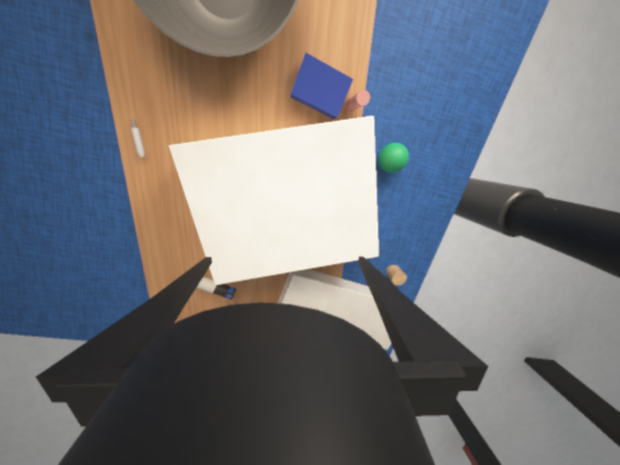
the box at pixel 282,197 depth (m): 0.293
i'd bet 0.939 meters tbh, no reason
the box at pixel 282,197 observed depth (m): 0.293
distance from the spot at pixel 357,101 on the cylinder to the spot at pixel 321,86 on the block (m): 0.055
